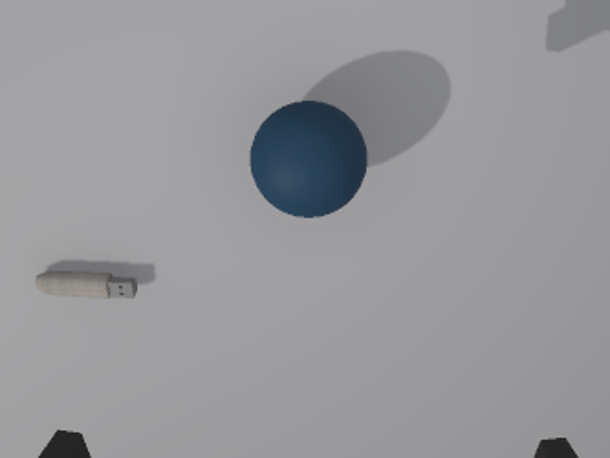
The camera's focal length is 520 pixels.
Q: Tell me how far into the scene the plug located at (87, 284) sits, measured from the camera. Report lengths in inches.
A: 8.9 inches
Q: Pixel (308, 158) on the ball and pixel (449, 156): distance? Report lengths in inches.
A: 2.9 inches
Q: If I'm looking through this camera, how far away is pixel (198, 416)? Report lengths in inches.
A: 10.7 inches
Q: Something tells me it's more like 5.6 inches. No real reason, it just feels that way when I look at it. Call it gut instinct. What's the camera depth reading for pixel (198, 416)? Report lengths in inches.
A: 10.7 inches
